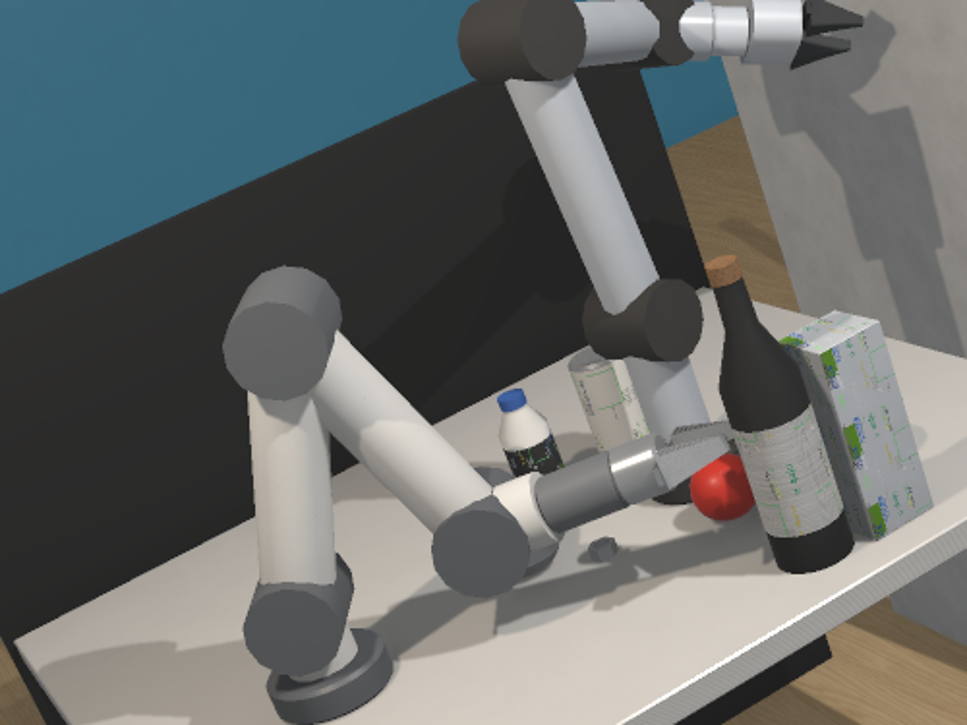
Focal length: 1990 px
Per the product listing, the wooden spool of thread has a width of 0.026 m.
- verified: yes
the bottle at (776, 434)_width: 0.07 m.
